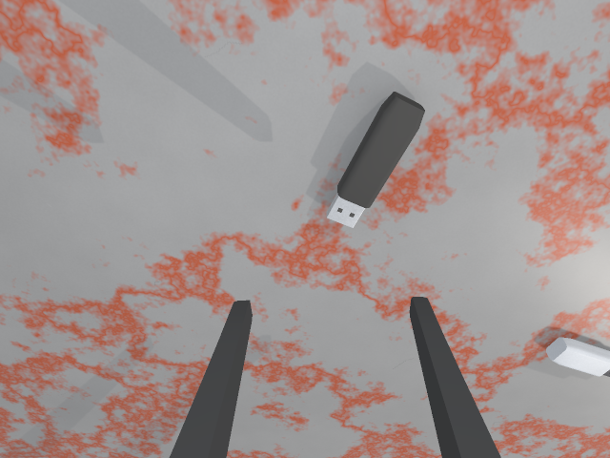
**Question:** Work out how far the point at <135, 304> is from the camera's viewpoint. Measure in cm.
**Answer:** 20

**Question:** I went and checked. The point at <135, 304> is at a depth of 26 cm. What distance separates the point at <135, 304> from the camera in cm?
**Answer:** 26

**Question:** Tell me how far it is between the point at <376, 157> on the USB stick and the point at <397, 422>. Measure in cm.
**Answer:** 25

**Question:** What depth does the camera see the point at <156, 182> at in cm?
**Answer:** 21

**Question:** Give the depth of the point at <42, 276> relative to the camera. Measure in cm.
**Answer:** 25

